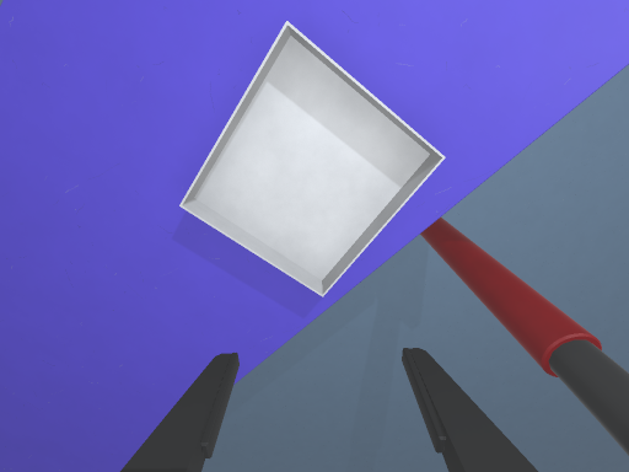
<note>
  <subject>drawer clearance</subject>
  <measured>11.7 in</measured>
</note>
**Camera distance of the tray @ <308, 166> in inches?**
14.3 in

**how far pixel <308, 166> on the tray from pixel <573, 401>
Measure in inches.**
90.1 in

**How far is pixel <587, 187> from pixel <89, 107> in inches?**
66.4 in

